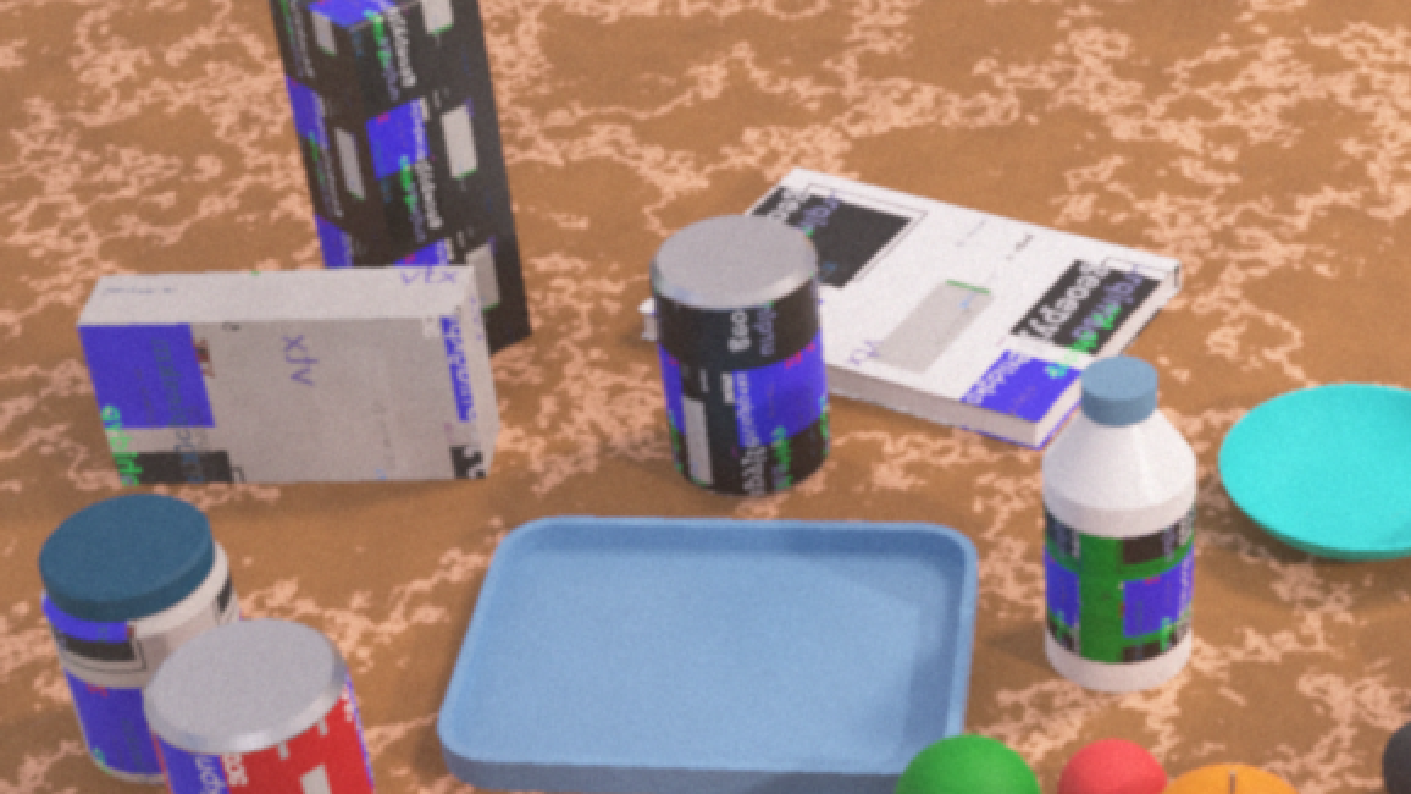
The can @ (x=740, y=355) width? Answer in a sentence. I'd say 74 mm.
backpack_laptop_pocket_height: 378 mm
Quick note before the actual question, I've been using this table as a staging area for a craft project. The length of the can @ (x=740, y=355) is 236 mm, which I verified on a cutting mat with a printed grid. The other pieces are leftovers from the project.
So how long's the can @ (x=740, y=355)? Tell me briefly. 236 mm.
